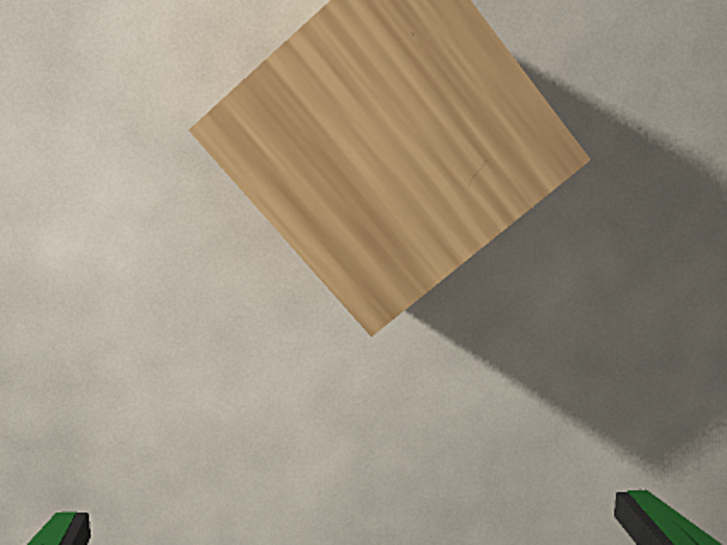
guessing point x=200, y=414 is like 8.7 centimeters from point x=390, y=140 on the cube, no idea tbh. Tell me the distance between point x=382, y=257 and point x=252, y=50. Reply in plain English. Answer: Around 8.2 centimeters, point to point.
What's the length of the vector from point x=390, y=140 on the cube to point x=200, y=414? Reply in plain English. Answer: Roughly 11.8 centimeters.
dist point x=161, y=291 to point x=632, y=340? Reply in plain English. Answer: Roughly 14.8 centimeters.
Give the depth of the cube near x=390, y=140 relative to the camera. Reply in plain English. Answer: About 14.6 centimeters.
